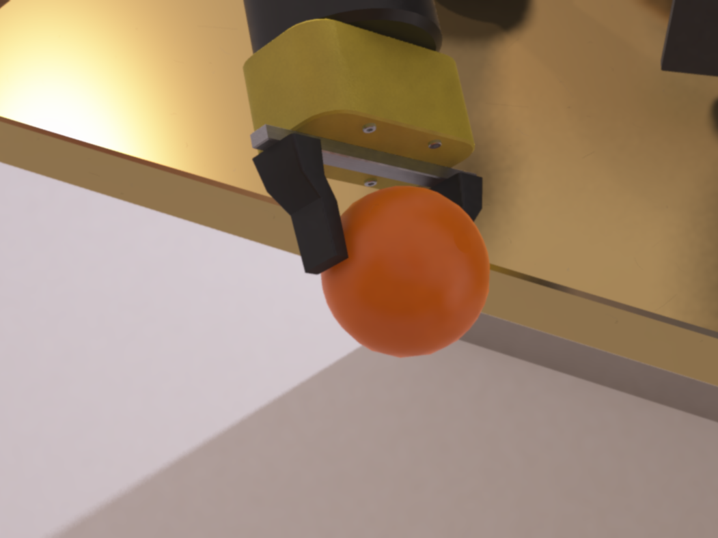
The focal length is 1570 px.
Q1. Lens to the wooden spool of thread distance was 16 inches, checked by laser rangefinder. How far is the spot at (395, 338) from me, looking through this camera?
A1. 21.2 inches

